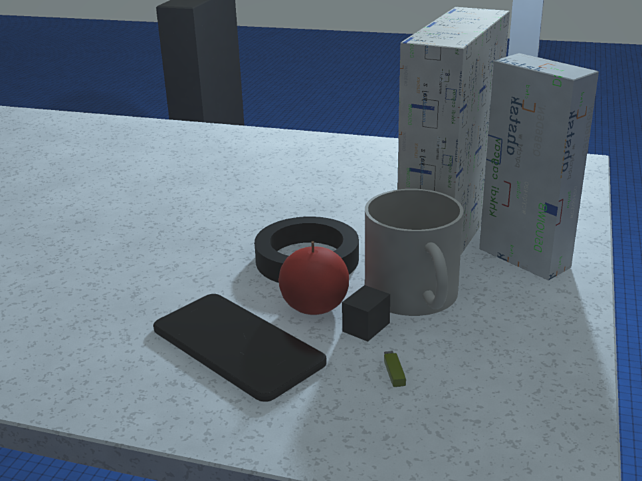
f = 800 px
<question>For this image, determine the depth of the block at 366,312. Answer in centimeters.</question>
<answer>I'd say 69.4 centimetres.</answer>
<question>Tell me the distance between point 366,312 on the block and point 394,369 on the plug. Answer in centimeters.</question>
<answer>About 6 centimetres.</answer>
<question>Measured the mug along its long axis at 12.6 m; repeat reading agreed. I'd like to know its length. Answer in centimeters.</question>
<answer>I think there's been a mix-up: it looks like 12.6 centimetres, not 12.6 m.</answer>
